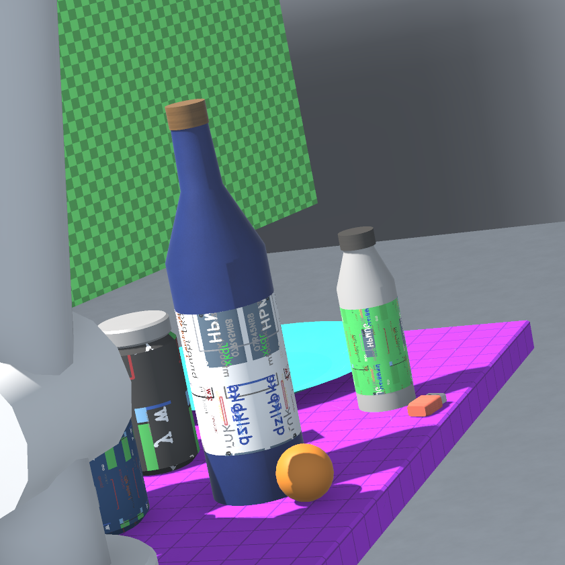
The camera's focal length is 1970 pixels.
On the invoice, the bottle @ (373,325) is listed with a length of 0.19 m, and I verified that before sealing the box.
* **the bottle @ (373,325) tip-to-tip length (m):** 0.19
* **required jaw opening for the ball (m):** 0.05
